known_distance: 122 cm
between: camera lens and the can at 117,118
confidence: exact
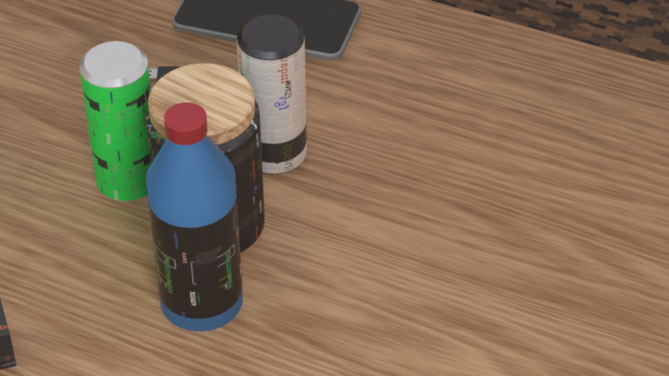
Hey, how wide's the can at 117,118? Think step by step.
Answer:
Depth: about 122.0 cm (given)
Endpoints: (87, 125), (145, 118)
Size in pixels = sqrt((145 - 87)^2 + (125 - 118)^2) = 58 px
Focal length: about 1800 px
True size = depth * size in pixels / focal length = 122.0 * 58 / 1800 = 3.9 cm
